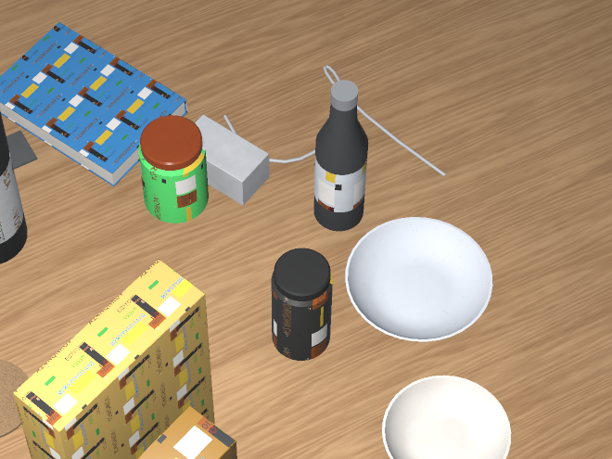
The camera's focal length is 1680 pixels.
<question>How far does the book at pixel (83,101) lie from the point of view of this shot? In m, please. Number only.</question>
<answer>2.1</answer>
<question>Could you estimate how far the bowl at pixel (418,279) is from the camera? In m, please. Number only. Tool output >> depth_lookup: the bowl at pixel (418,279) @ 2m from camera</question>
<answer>2</answer>
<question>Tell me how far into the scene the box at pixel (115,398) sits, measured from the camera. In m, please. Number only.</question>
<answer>1.6</answer>
